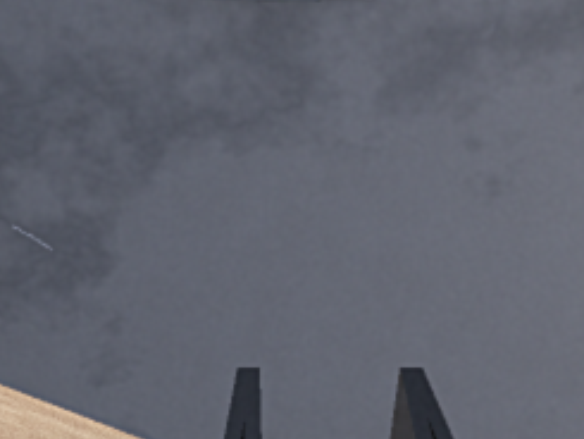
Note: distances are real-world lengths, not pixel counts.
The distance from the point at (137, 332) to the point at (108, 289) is 2 cm.
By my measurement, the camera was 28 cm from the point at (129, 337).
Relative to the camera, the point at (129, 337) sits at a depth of 28 cm.
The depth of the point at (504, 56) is 22.5 cm.
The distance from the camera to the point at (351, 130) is 23.7 cm.
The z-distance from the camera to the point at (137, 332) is 27.9 cm.
